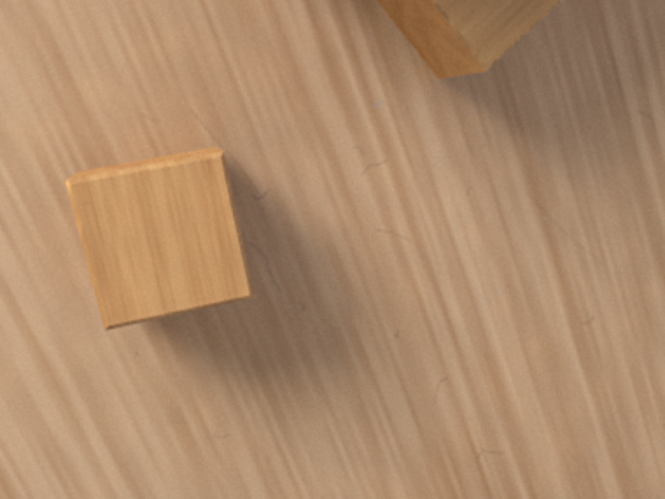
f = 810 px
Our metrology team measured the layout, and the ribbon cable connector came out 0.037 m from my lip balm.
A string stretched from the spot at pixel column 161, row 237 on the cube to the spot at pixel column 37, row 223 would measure 0.037 m.
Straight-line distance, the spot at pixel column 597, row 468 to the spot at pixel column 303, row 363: 0.085 m.
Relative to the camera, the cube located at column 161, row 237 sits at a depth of 0.149 m.
